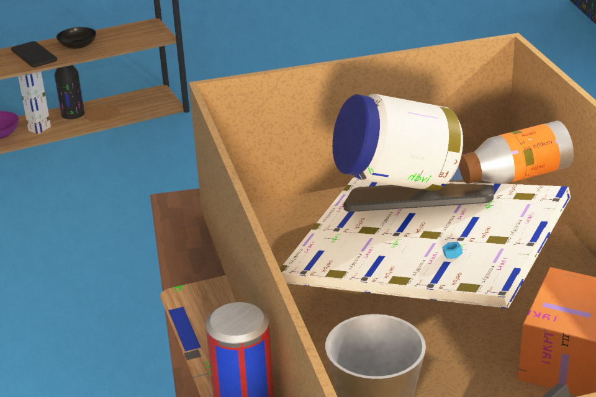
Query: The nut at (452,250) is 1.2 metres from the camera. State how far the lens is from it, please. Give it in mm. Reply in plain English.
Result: The camera is 1200 millimetres from the nut at (452,250).
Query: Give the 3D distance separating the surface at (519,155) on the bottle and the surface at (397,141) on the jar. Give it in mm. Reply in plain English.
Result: It comes to 158 millimetres.
